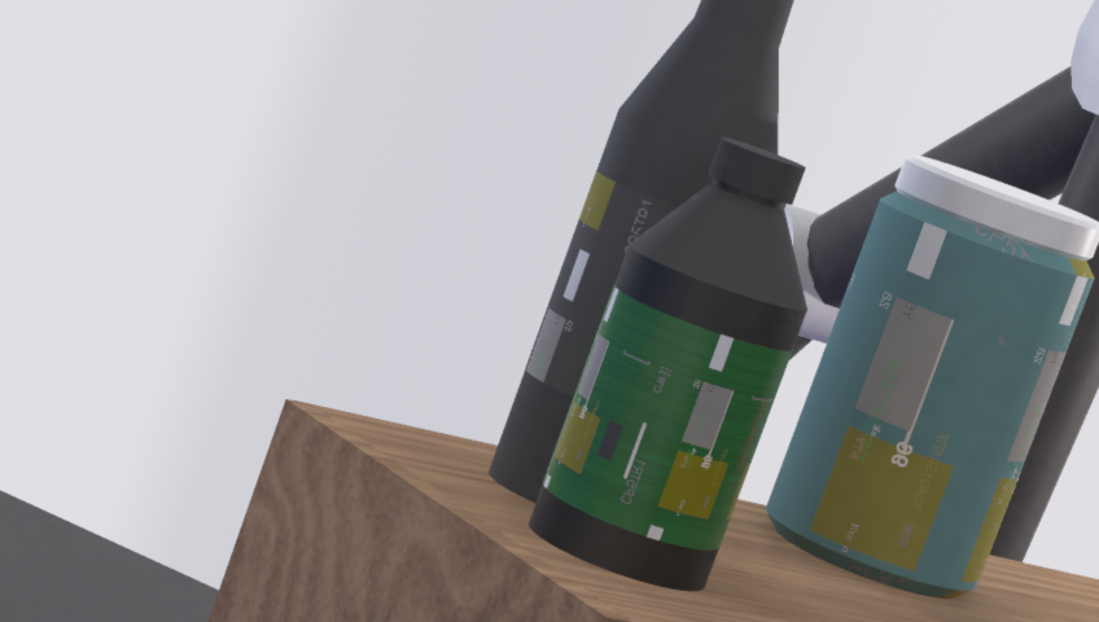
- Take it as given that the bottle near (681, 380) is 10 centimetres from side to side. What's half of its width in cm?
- 5 centimetres.
